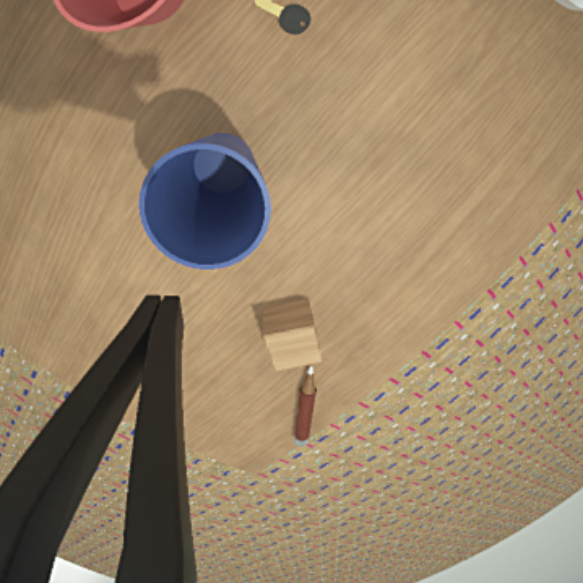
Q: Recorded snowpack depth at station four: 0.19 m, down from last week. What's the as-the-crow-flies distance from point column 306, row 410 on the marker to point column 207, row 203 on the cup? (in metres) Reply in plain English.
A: A straight line from point column 306, row 410 on the marker to point column 207, row 203 on the cup would be 0.25 m long.
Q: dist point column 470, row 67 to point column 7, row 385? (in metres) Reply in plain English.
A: Taking depth into account, point column 470, row 67 and point column 7, row 385 are 2.01 m apart.
